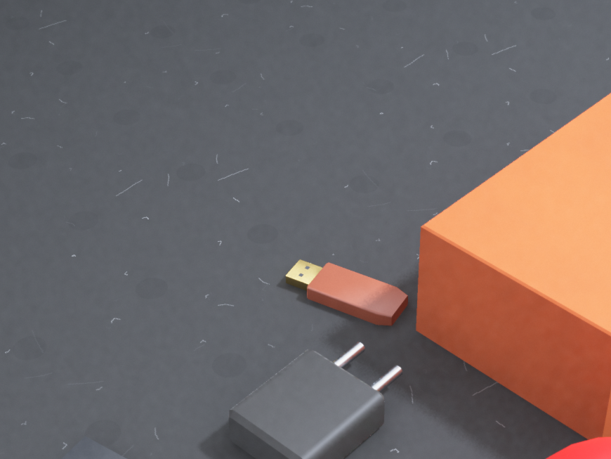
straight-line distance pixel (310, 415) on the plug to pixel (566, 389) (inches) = 4
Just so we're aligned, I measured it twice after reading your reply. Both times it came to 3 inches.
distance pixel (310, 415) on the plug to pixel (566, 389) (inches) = 3
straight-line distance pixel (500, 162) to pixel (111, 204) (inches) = 6
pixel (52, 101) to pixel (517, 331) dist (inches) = 9
